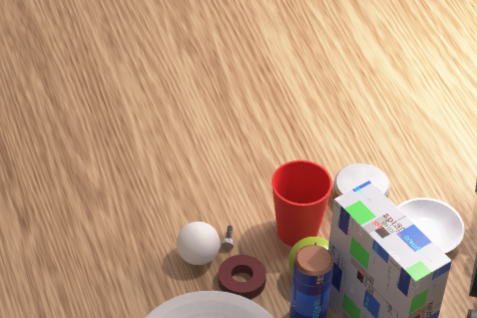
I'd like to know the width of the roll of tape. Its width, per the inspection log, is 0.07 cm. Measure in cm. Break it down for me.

0.07 cm can't be right, so I'll go by the picture.
Distance from the camera ≈ 190.5 cm
Endpoints: (218, 276), (266, 276)
Apparent size = 266 - 218 = 48 px
Focal length ≈ 1330 px
True size = distance from the camera · apparent size / focal length = 190.5 · 48 / 1330 = 6.9 cm
